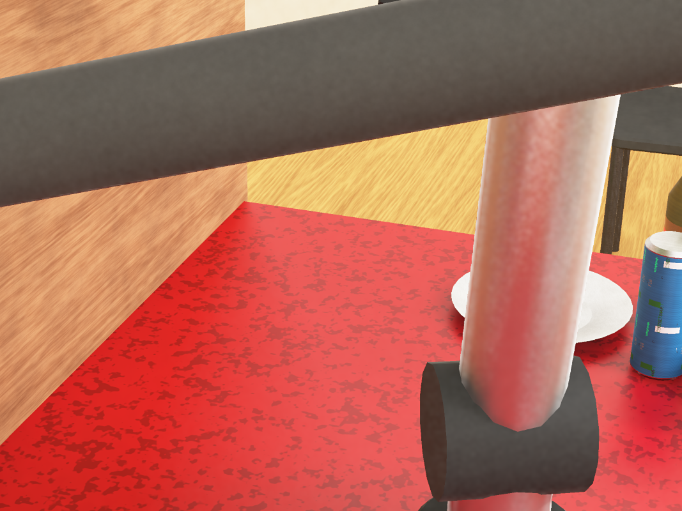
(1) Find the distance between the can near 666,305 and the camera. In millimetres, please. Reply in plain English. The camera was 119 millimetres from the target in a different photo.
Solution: About 1208 millimetres from the camera.
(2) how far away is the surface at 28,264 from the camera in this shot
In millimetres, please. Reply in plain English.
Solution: The camera is 1133 millimetres from the surface at 28,264.
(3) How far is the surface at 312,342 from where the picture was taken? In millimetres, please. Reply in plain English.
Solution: Close to 1302 millimetres.
